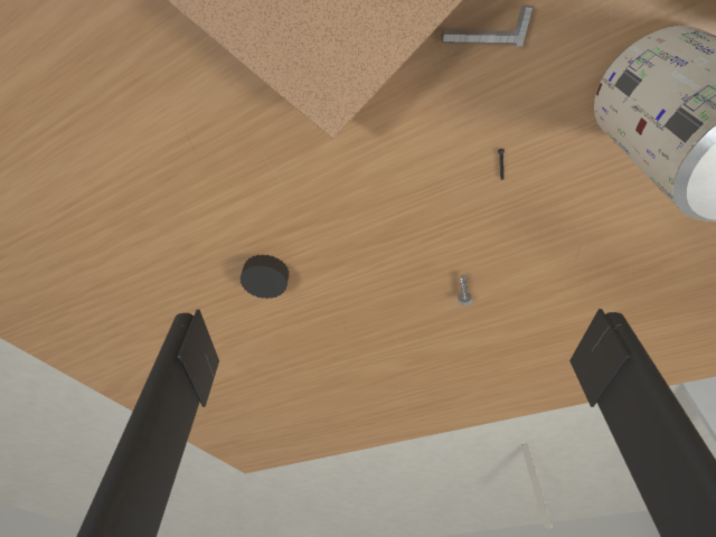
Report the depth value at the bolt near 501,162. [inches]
Looks like 12.5in.
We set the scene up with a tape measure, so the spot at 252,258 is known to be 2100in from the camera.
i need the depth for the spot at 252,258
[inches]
I think there's been a mix-up: it looks like 15.3in, not 2100in.
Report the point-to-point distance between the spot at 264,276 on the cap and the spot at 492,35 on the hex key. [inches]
~10.5in
